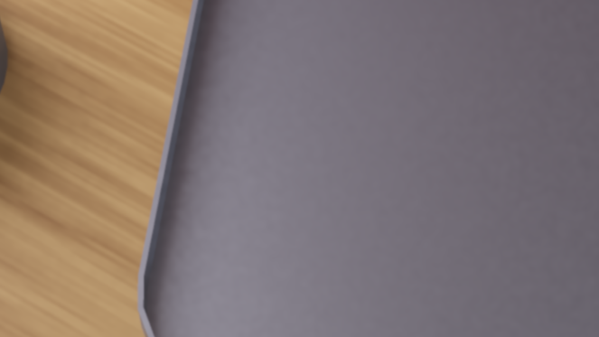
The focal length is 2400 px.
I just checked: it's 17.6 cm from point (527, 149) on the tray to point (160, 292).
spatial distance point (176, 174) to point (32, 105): 8 cm.
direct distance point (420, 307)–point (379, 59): 13.3 cm.
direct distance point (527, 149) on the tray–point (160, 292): 17.6 cm.
